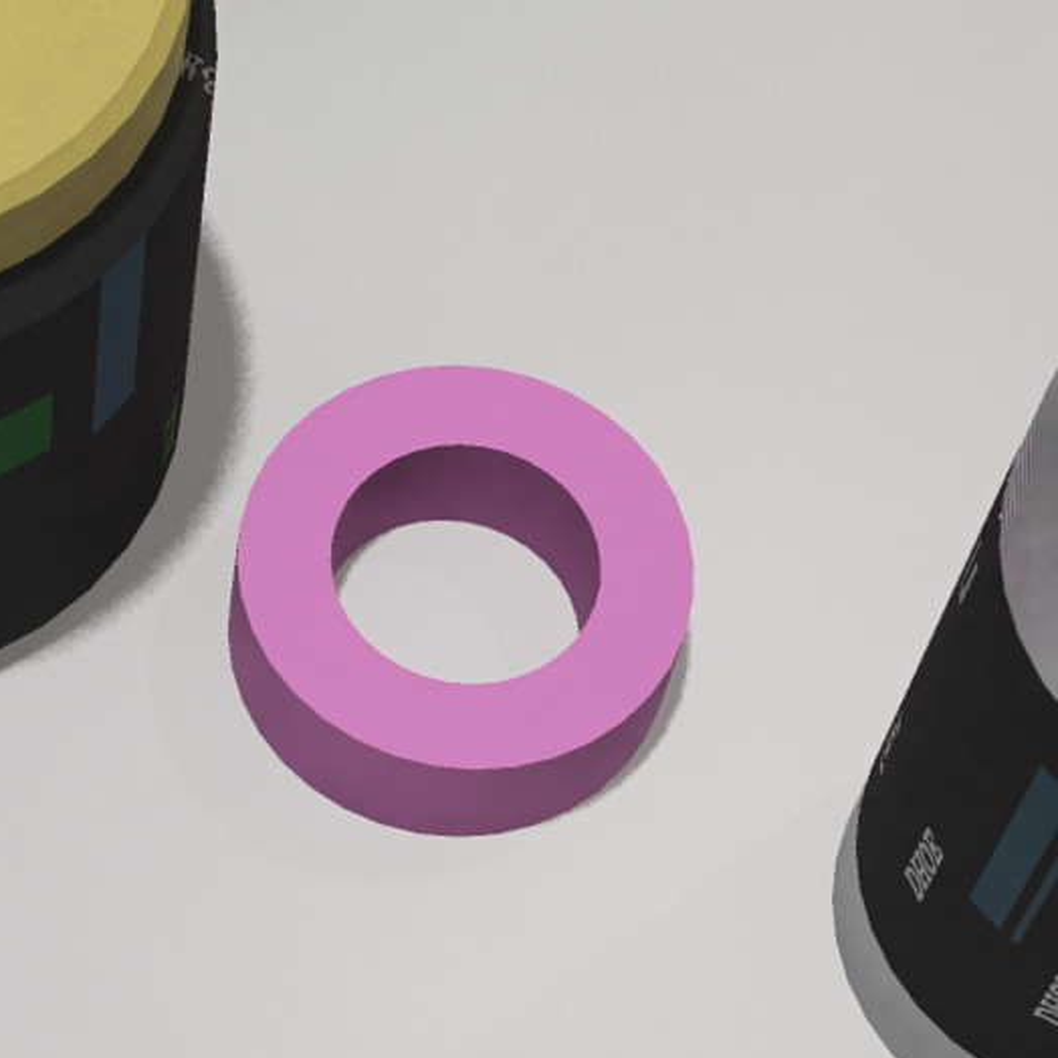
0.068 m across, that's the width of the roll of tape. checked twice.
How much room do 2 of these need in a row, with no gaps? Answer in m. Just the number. 0.136
